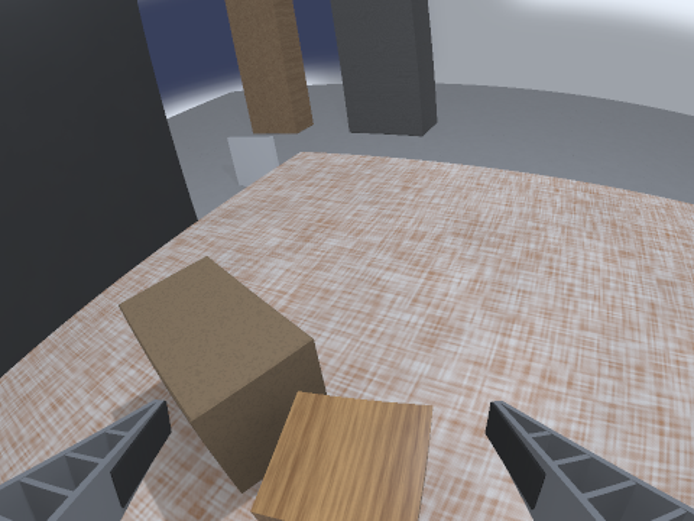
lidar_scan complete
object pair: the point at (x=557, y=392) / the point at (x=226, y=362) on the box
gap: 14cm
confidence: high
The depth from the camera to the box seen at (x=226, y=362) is 12.6cm.
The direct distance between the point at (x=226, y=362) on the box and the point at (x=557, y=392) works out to 14cm.
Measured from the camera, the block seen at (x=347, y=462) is 10.4cm away.
